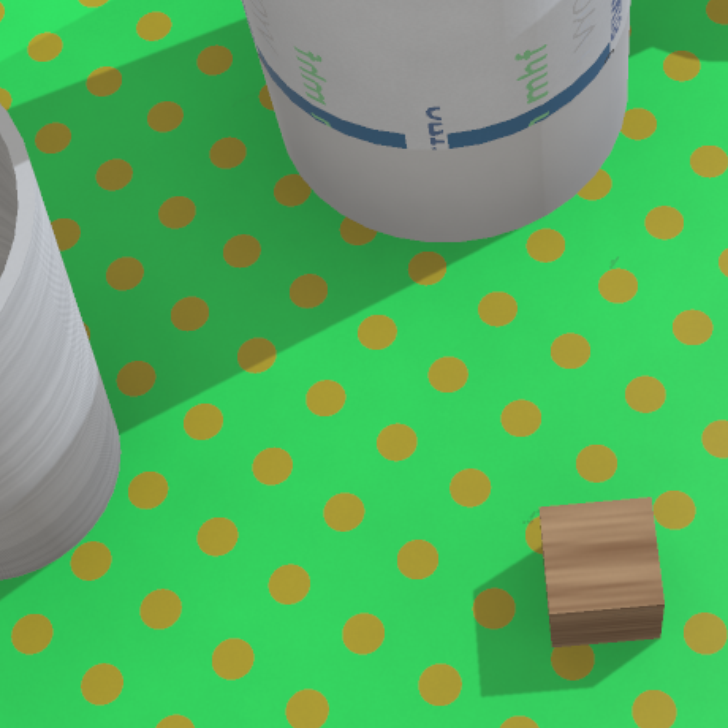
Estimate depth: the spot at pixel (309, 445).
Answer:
I'd say 38.6 centimetres.
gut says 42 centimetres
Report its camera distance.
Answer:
The spot at pixel (309, 445) sits about 38.6 centimetres away.
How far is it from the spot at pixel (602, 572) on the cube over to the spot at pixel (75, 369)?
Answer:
Just about 11.3 centimetres.
